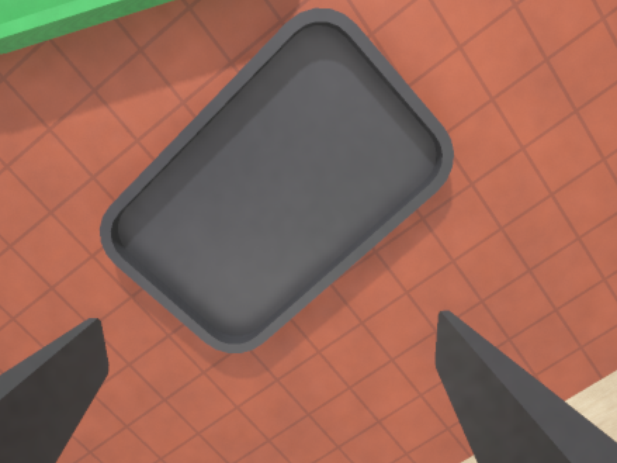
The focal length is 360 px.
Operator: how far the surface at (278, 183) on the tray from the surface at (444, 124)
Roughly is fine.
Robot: I'd say 12 centimeters.
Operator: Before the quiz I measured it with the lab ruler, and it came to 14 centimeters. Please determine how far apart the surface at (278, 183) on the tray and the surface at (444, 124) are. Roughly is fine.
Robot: I get 14 centimeters.
